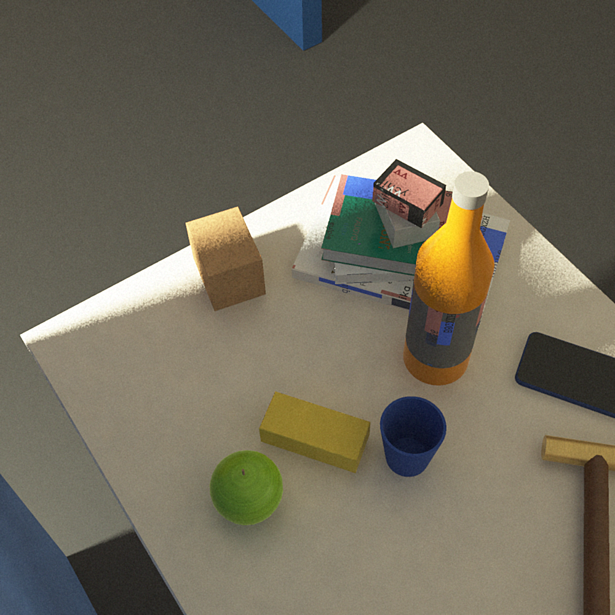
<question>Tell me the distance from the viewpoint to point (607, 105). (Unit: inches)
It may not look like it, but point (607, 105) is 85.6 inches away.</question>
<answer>85.6 inches</answer>
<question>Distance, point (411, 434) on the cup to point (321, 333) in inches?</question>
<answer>6.6 inches</answer>
